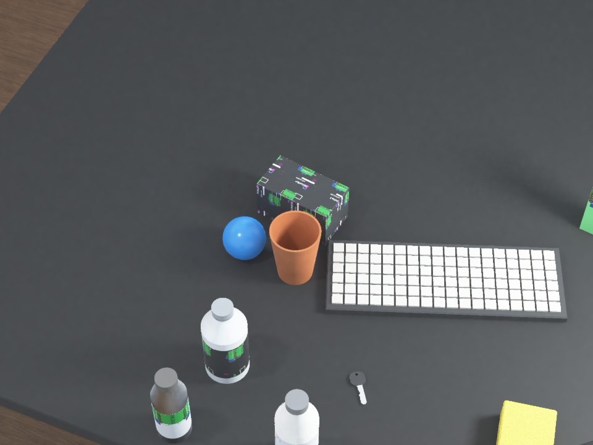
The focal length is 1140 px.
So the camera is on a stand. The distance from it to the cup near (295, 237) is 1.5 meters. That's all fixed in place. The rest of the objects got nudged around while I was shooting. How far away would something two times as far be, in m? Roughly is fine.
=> 3 meters
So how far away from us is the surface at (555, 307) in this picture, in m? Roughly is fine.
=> 1.5 meters
